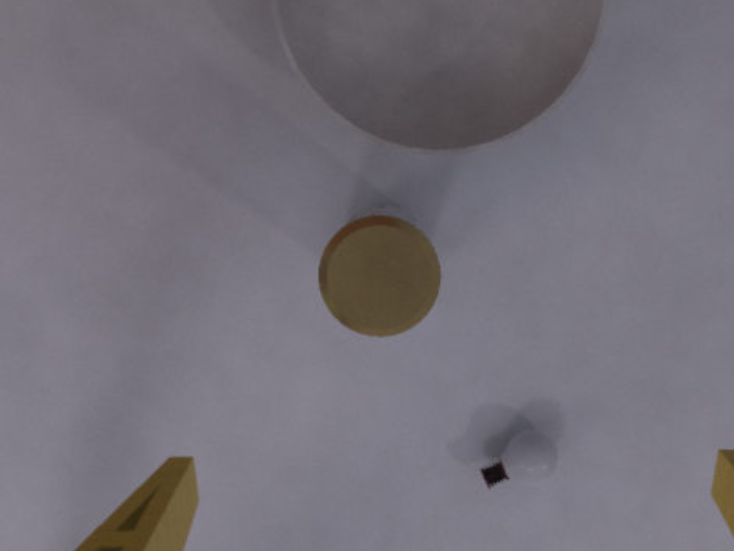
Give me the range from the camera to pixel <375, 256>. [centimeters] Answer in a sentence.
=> The camera is separated from pixel <375, 256> by 30.1 centimeters.
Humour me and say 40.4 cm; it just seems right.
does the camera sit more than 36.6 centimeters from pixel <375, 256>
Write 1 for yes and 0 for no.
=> 0
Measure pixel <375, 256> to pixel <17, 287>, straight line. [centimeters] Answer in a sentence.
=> The vector from pixel <375, 256> to pixel <17, 287> has a length of 26.2 centimeters.
